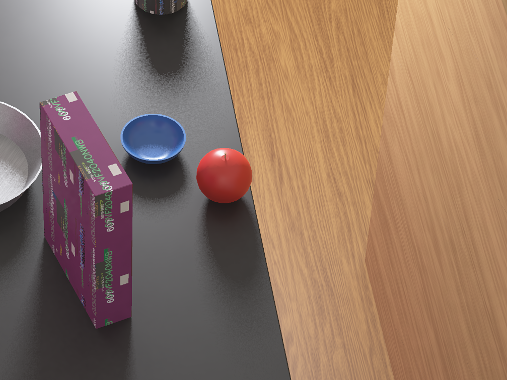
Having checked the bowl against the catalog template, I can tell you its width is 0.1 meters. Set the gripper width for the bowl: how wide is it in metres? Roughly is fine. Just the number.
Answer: 0.1
